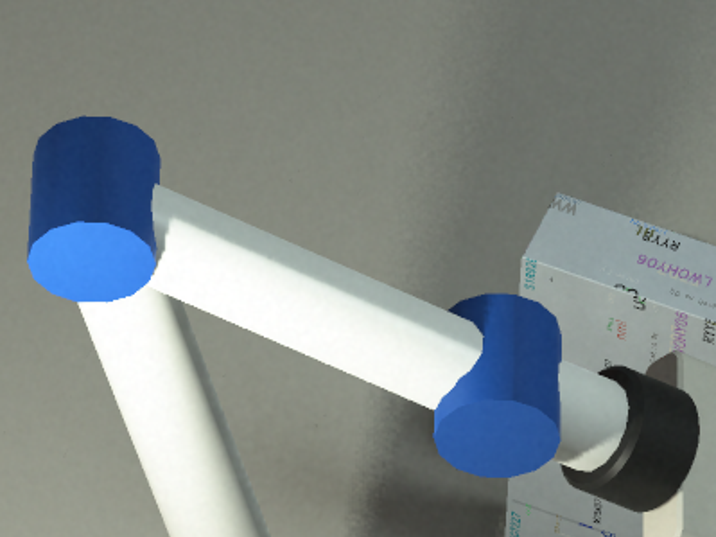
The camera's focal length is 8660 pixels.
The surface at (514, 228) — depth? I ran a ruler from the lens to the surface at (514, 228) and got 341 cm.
341 cm.
